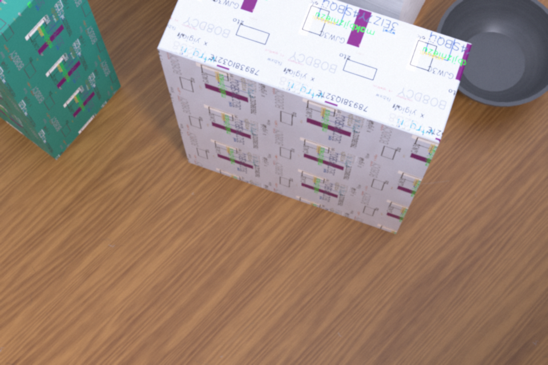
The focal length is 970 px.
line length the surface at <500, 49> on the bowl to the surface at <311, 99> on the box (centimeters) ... 27.3
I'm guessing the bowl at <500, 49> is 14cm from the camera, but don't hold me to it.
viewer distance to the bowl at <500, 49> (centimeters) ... 73.7
